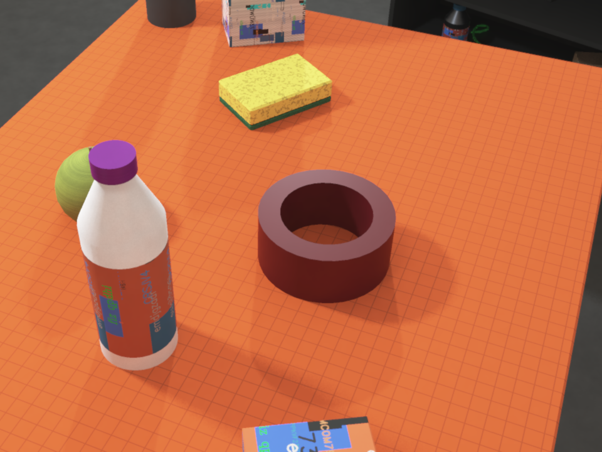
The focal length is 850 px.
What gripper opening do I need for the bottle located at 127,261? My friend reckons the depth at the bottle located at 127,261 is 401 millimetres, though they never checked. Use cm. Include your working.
Depth ≈ 57.3 cm
Edges: (84, 262), (169, 247)
Size in pixels = sqrt((169 - 84)^2 + (262 - 247)^2) = 86 px
True size = depth * size in pixels / focal length = 57.3 * 86 / 850 = 5.8 cm
